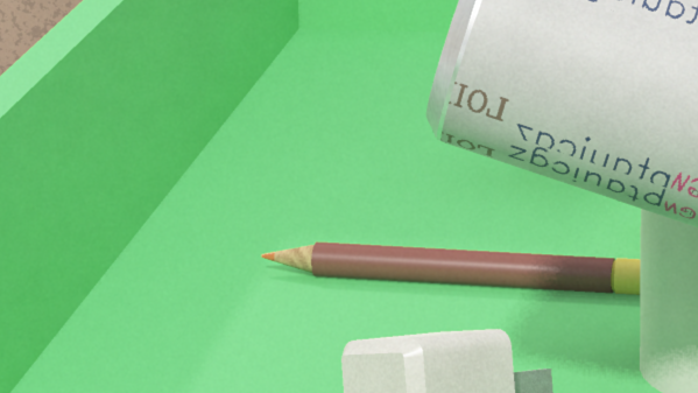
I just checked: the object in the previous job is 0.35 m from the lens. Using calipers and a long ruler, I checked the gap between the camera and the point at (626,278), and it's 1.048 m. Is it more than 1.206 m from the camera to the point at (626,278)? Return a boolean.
false

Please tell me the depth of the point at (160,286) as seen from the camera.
about 1.075 m

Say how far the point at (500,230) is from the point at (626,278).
about 0.087 m

